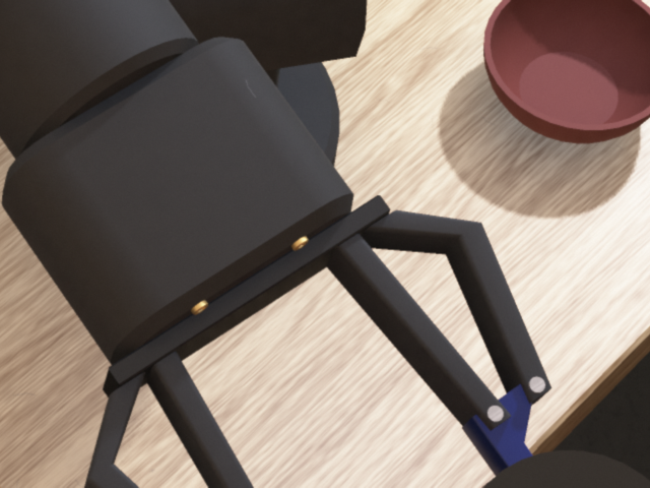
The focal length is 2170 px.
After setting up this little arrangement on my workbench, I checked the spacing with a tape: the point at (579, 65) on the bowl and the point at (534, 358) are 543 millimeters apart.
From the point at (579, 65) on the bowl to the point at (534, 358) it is 543 millimeters.
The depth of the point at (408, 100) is 1281 millimeters.
